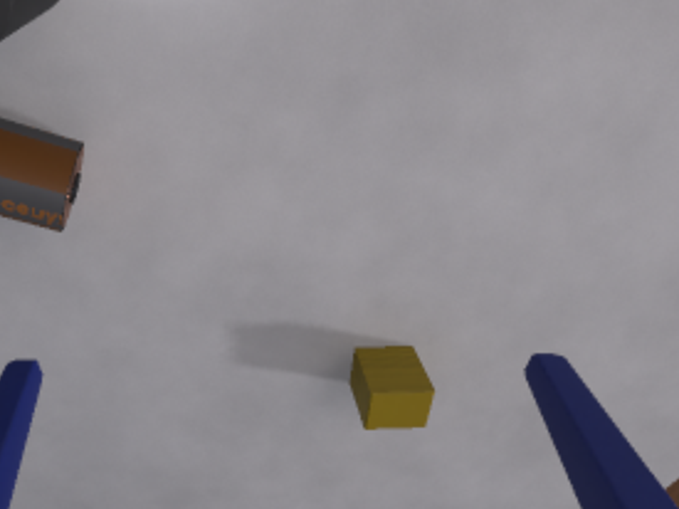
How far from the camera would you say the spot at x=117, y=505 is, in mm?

About 301 millimeters

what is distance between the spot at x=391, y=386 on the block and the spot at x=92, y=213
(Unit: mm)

About 146 millimeters

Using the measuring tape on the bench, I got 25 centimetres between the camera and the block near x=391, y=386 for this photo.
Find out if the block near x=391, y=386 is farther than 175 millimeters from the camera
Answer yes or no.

Yes

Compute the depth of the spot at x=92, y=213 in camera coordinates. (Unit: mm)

About 208 millimeters

